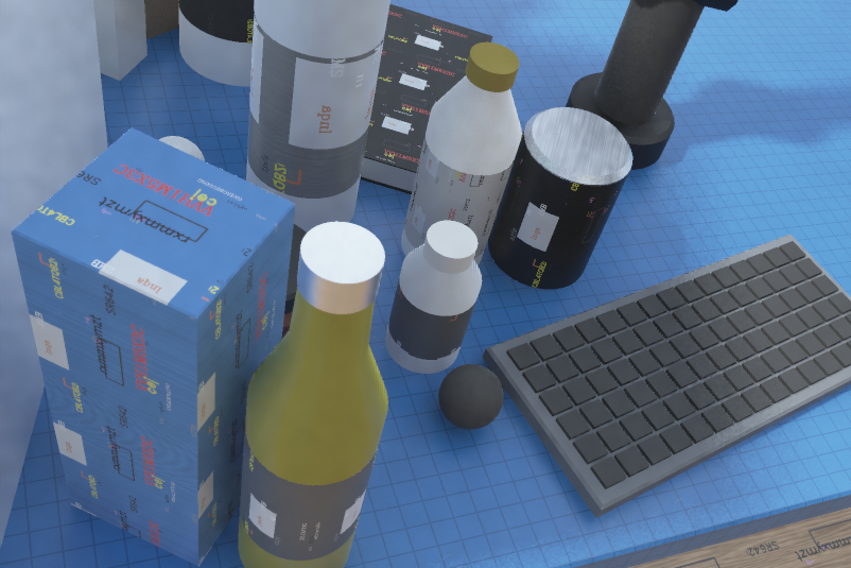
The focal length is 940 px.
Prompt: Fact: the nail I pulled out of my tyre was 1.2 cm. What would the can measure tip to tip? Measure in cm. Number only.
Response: 12.6

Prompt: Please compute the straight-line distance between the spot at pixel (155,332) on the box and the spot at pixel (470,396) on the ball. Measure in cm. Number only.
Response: 23.5

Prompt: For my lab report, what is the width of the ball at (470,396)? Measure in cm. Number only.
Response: 3.9

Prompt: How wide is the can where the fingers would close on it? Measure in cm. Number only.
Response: 7

